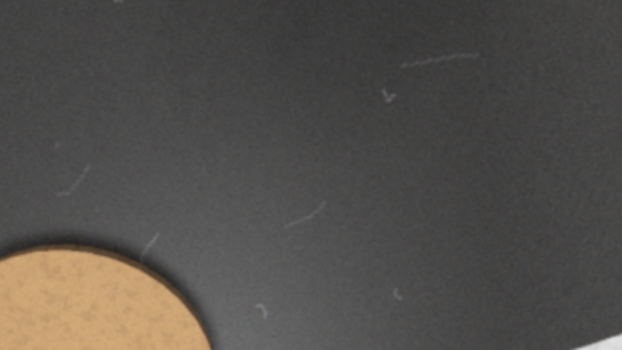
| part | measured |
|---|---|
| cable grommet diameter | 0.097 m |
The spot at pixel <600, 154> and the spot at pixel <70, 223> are 0.153 m apart.
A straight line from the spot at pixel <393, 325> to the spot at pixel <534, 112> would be 0.075 m long.
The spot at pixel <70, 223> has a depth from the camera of 0.181 m.
